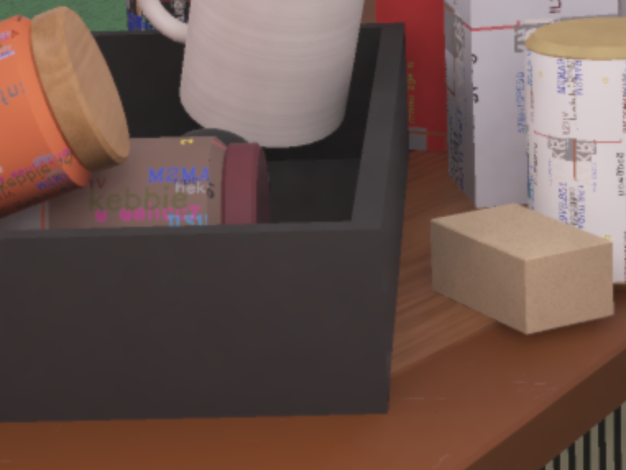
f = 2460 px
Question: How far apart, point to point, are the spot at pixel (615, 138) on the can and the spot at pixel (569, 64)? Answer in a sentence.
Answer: Measured in 3D, the distance from the spot at pixel (615, 138) on the can to the spot at pixel (569, 64) is 1.5 inches.

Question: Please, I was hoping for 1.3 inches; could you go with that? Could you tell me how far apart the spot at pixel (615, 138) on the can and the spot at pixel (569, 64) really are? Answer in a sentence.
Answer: The direct distance between the spot at pixel (615, 138) on the can and the spot at pixel (569, 64) works out to 1.5 inches.

